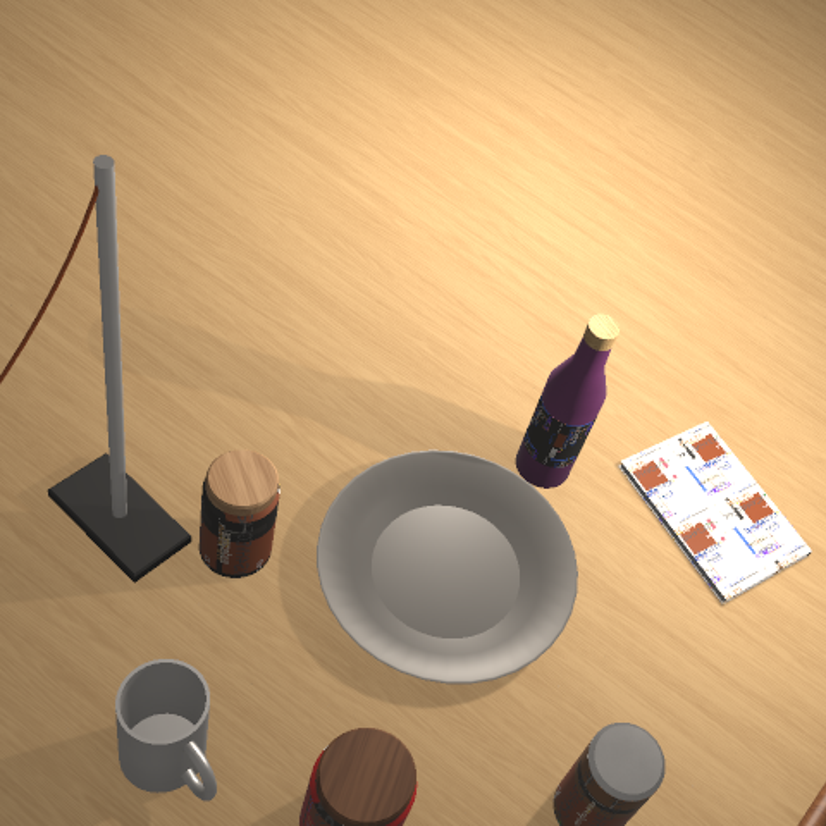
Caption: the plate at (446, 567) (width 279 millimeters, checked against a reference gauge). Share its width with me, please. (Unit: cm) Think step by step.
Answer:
Real span: about 27.9 cm (from the question)
No estimate is needed, so the answer is 27.9 cm.
